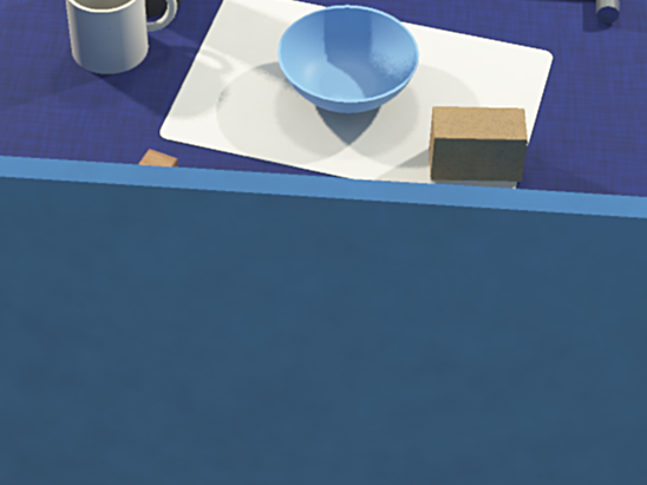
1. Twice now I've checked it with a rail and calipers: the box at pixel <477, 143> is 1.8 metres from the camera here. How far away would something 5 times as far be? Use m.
9 metres
